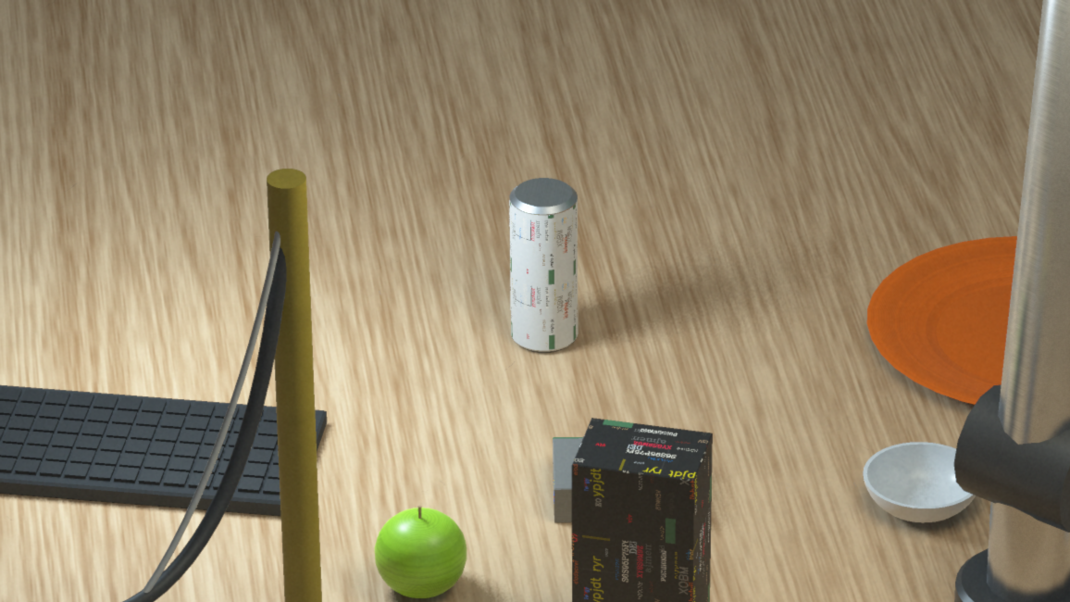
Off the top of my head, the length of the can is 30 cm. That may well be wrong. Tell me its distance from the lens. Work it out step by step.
Physical span ~ 14.1 cm
Edge pixels: (543, 178), (543, 352)
Span in pixels = 352 - 178 = 174 px
Focal length ~ 4770 px
Distance from the camera = focal length * physical span / span in pixels = 4770 * 14.1 / 174 = 386.5 cm
